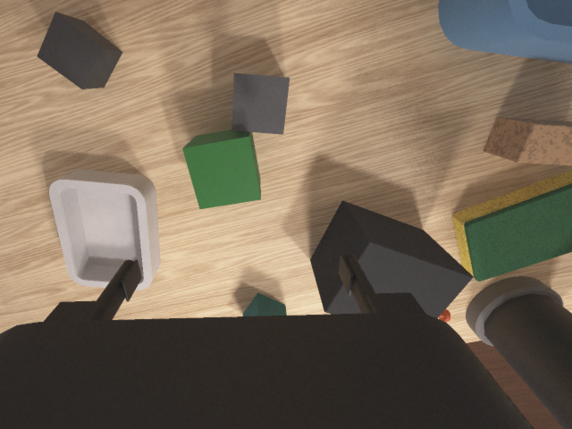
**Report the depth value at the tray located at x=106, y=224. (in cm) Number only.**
26.9

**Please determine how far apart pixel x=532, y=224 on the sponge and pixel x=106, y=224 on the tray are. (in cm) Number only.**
39.8

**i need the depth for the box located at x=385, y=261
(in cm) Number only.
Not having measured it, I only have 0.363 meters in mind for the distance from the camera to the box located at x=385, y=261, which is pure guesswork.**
22.4

